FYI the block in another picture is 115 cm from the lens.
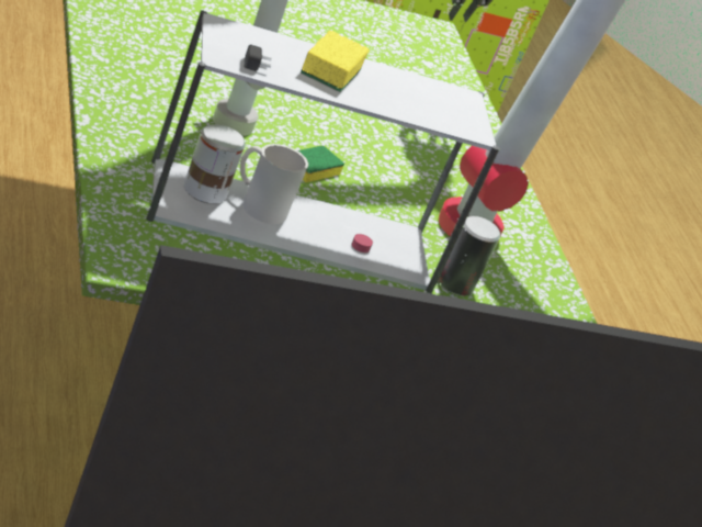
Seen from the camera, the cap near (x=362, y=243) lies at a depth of 252 cm.
